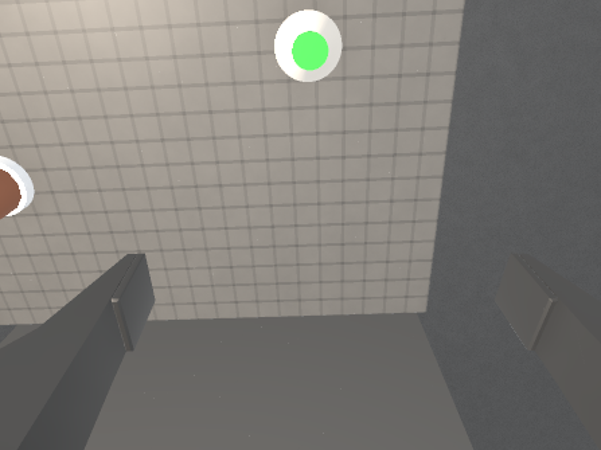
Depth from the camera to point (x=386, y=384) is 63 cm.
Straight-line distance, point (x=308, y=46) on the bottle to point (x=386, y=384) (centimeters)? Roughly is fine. roughly 53 cm
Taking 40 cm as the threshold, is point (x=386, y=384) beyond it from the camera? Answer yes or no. yes
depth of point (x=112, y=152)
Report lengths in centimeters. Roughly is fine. roughly 52 cm
